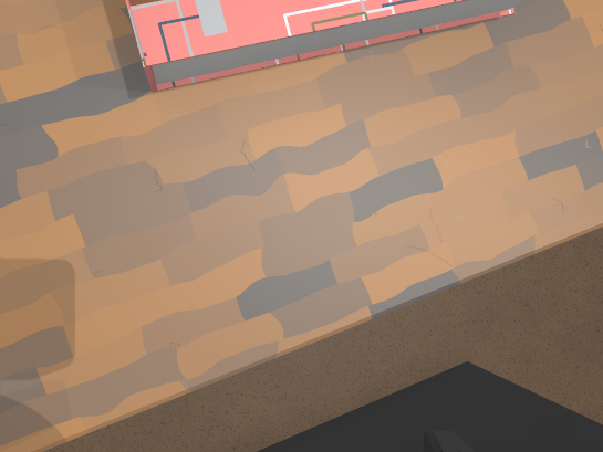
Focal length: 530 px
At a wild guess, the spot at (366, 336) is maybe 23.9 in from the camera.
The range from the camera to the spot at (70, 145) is 7.3 in.
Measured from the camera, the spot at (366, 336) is 35.2 in away.
